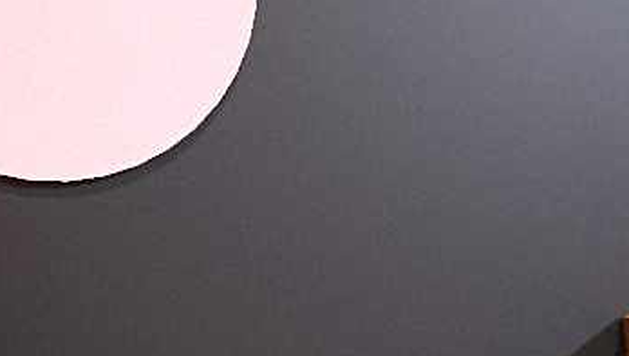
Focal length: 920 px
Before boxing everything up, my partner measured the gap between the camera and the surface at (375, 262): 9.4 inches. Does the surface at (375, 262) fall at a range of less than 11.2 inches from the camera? yes
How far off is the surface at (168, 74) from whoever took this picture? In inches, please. 8.9
